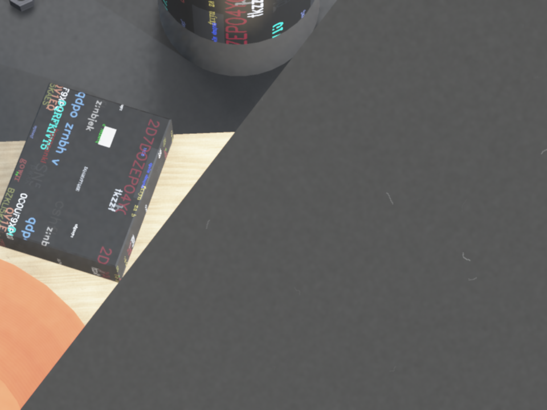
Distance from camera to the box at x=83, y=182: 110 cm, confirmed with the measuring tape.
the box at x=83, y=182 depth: 110 cm.
